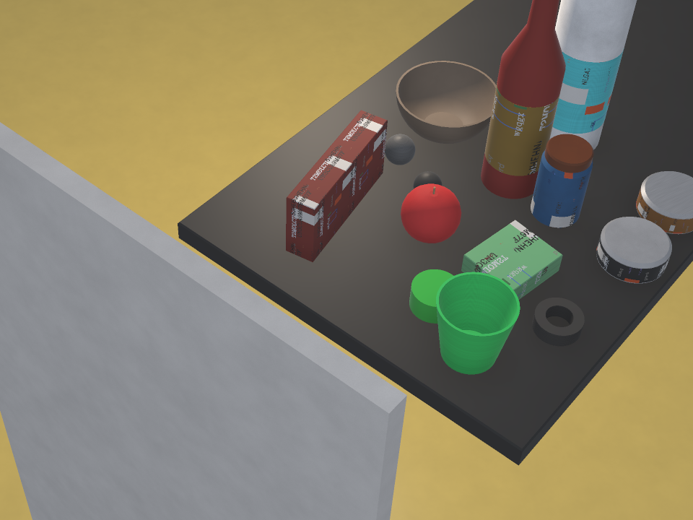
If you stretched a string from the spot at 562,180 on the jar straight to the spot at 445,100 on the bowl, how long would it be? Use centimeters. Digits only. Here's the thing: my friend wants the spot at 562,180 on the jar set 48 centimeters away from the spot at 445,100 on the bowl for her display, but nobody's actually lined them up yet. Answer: 26.8
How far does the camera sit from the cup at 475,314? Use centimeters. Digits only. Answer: 131.9
